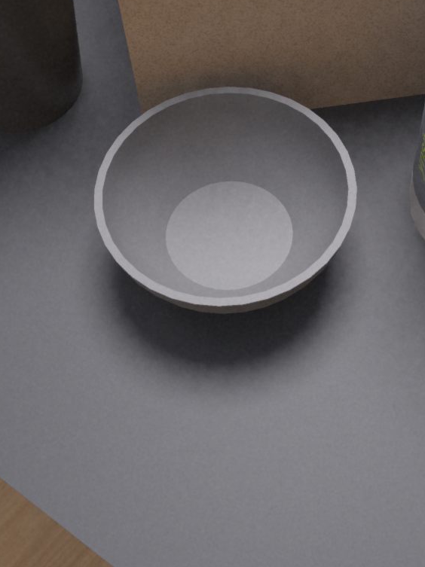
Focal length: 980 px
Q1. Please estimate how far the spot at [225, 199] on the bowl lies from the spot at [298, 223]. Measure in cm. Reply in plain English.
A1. The segment joining the spot at [225, 199] on the bowl and the spot at [298, 223] has a length of 3.1 centimetres.

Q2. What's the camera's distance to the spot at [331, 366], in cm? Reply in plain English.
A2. The camera is separated from the spot at [331, 366] by 35.5 centimetres.

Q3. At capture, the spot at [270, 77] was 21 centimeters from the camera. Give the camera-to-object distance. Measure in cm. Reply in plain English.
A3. The distance between the lens and the spot at [270, 77] is 21 centimetres.

